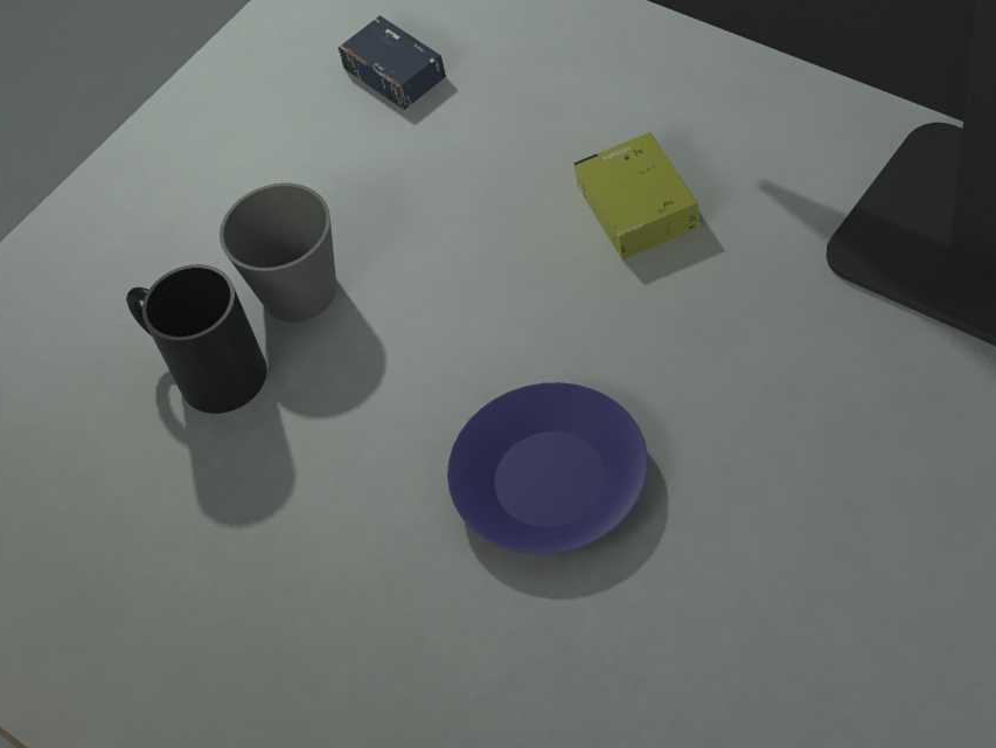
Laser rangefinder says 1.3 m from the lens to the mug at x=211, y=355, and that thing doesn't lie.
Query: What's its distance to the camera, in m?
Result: 1.3 m from the camera.
